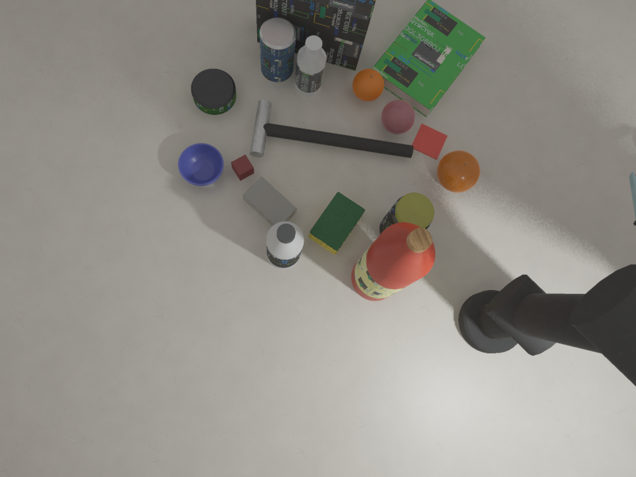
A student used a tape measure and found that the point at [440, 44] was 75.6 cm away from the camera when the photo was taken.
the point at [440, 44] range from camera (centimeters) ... 75.6
